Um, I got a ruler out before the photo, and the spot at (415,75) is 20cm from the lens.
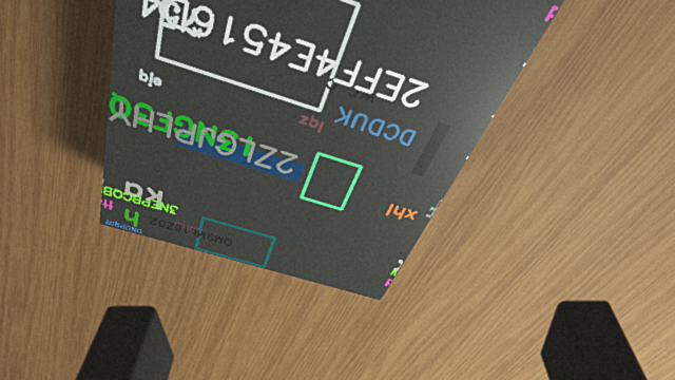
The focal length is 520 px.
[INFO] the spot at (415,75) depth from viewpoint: 20cm.
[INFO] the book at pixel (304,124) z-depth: 22cm.
